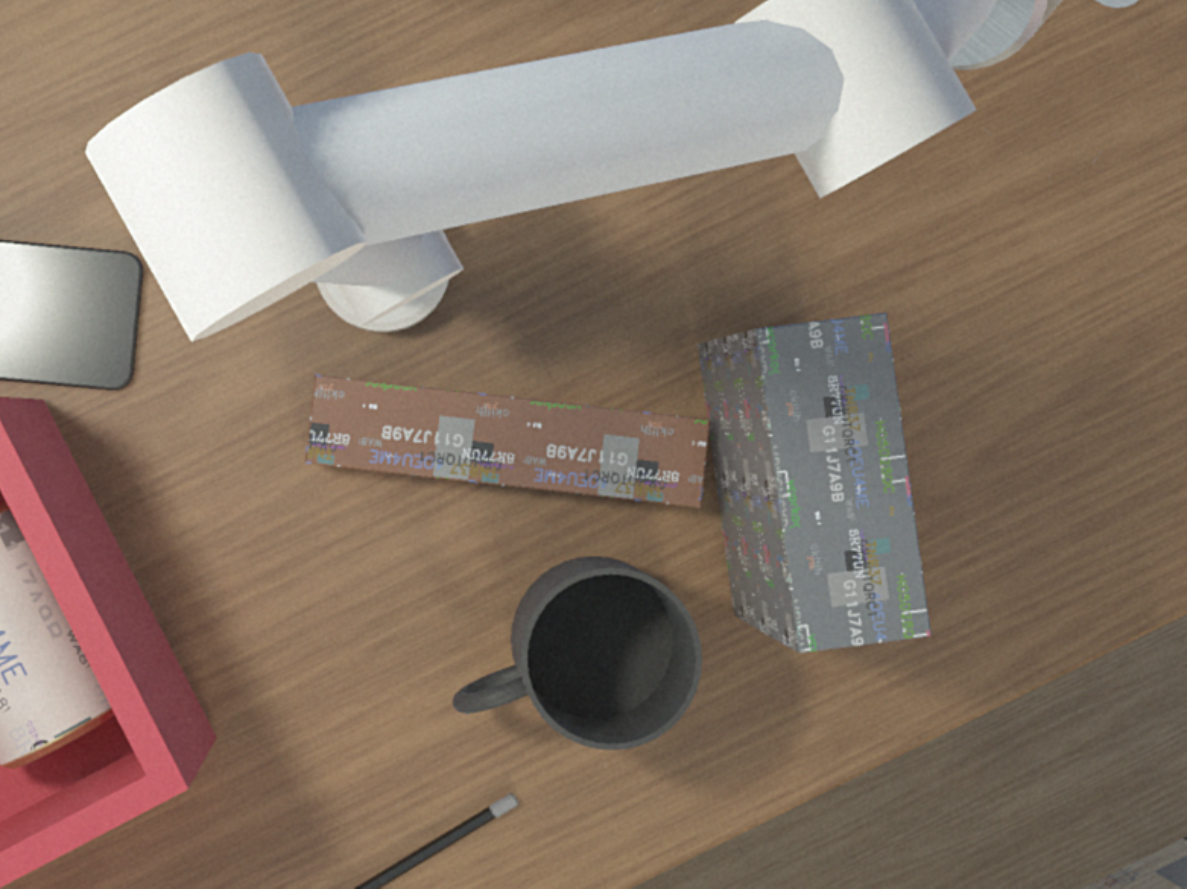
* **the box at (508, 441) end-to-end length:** 20.2 centimetres
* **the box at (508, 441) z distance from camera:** 119.1 centimetres
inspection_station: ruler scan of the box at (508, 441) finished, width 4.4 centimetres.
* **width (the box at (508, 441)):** 4.4 centimetres
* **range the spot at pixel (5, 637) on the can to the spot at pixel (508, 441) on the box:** 27 centimetres
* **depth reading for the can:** 115.4 centimetres
